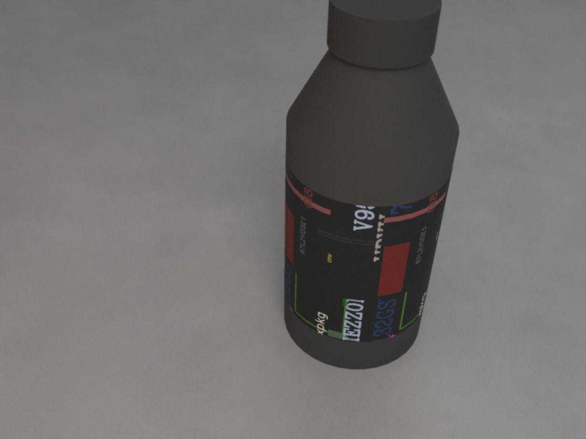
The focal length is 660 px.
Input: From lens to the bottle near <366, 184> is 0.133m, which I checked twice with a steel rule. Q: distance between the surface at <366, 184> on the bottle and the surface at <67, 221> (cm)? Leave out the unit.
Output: 12
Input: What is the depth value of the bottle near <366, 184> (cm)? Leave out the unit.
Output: 13.3
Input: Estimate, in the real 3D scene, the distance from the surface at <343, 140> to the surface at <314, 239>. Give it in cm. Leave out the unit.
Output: 2.7
